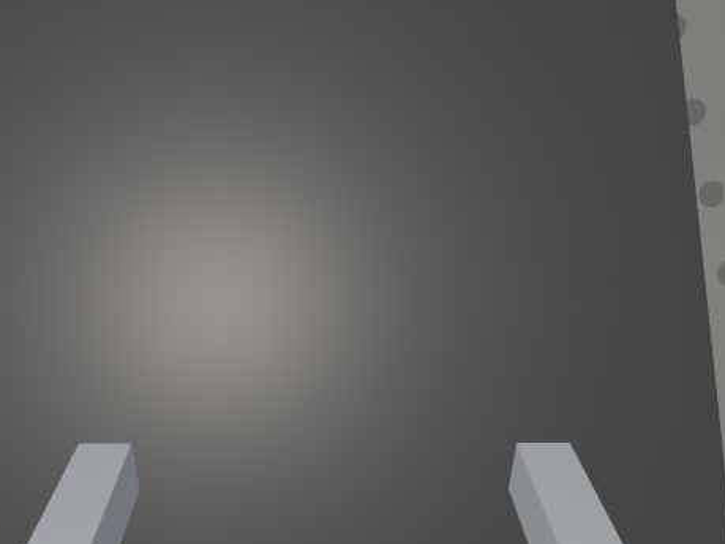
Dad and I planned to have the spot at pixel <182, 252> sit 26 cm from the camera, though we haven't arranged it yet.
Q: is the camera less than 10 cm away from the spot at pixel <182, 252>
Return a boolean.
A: False
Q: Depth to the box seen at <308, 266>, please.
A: 15 cm
